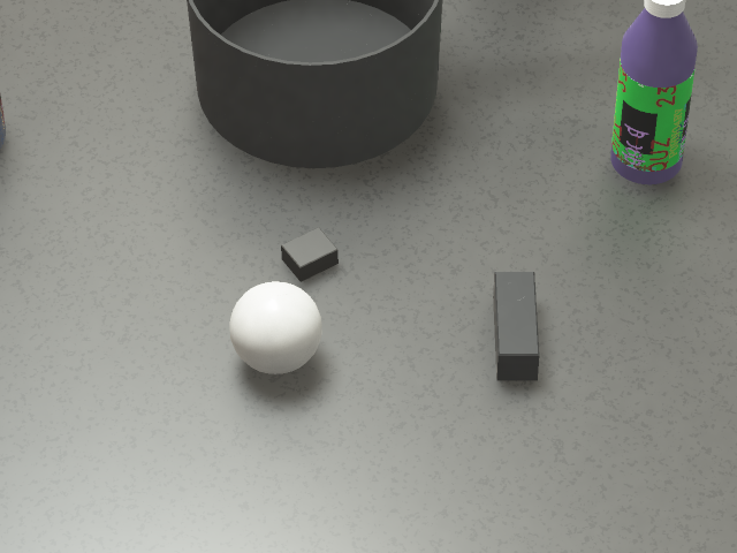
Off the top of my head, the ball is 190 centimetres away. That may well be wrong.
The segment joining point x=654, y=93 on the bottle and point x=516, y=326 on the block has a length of 21 centimetres.
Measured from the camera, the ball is 177 centimetres away.
